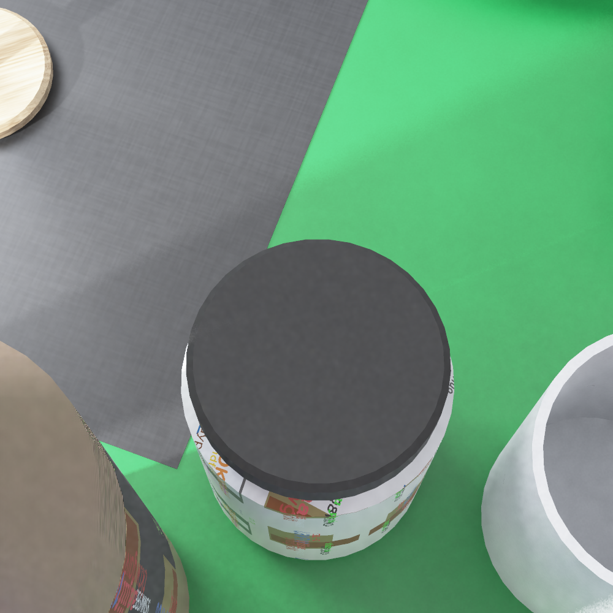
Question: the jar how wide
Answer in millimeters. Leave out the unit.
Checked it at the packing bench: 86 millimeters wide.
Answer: 86

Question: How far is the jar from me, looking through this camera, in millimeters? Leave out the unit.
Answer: 355

